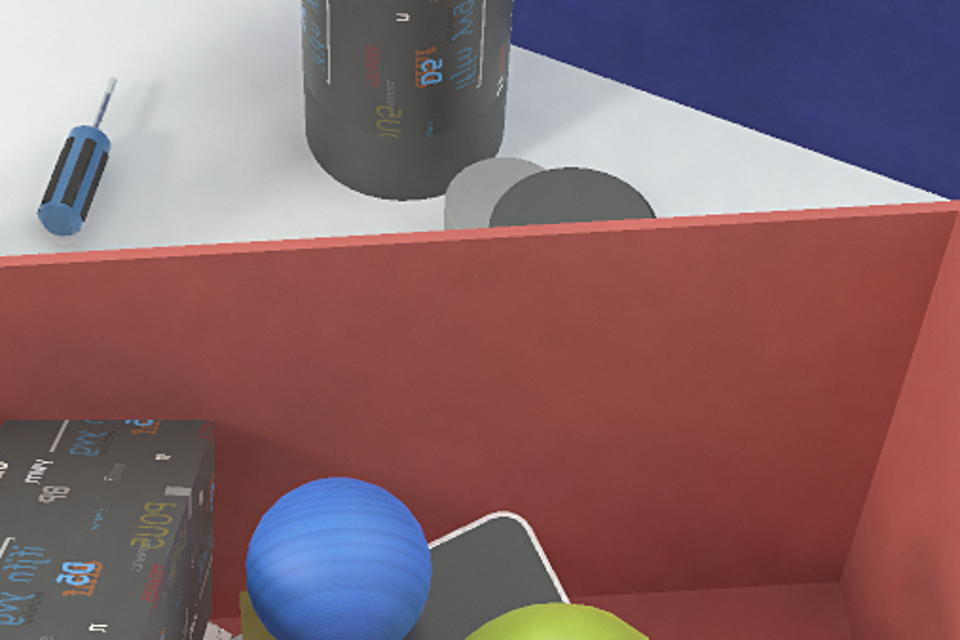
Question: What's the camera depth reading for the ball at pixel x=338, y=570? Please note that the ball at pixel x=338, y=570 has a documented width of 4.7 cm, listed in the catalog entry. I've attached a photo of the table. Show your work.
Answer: Real size = 4.7 cm (your figure)
Edge pixels: (273, 636), (403, 506)
Apparent size = sqrt((403 - 273)^2 + (636 - 506)^2) = 184 px
Focal length: about 2350 px
Distance = focal length * real size / apparent size = 2350 * 4.7 / 184 = 60.0 cm
